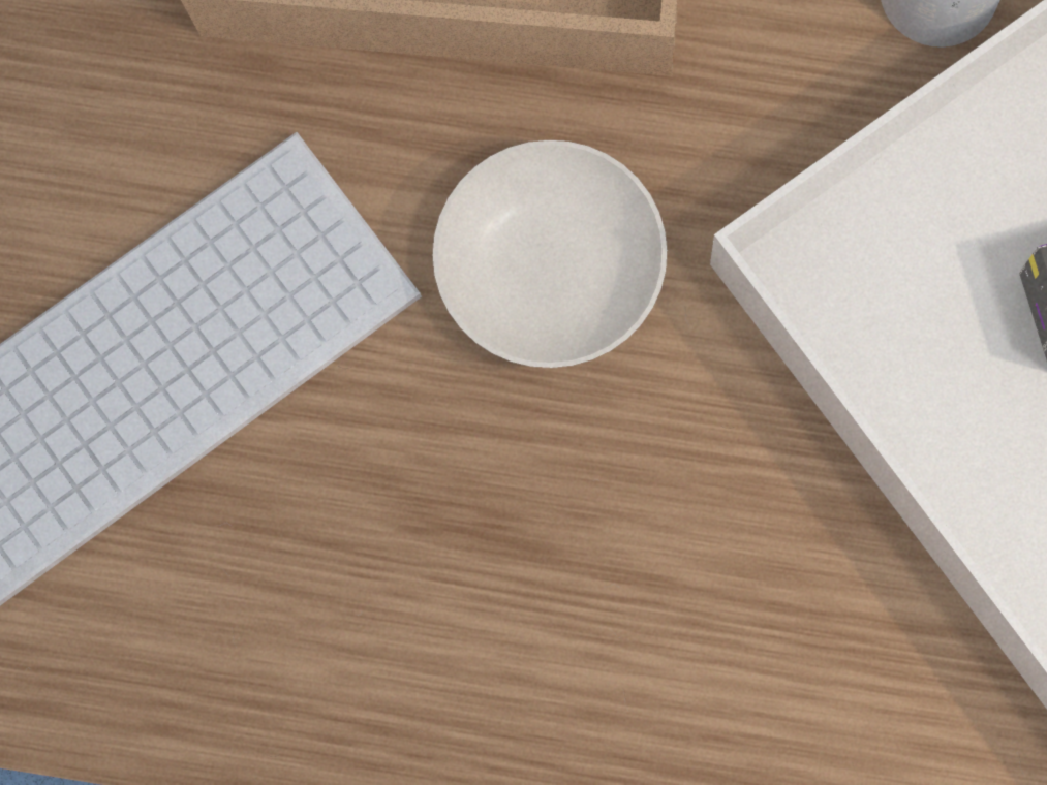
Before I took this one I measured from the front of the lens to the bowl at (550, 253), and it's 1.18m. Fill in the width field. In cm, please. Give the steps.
Depth ~ 118.0 cm (from the question)
Opposite edges: (433, 254), (666, 254)
Size in the image = 666 - 433 = 233 px
Focal length ~ 2310 px
Actual size = depth * size in the image / focal length = 118.0 * 233 / 2310 = 11.9 cm
